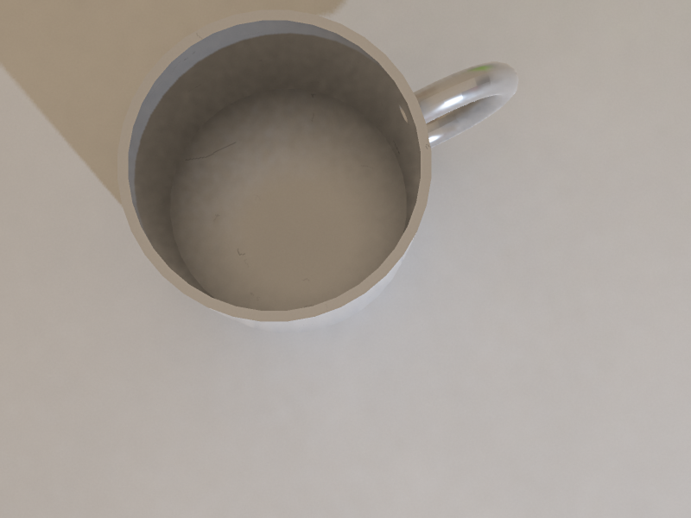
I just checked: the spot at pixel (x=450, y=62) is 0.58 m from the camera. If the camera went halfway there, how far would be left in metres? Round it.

0.29

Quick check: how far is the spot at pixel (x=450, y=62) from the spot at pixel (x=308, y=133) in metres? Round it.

0.06

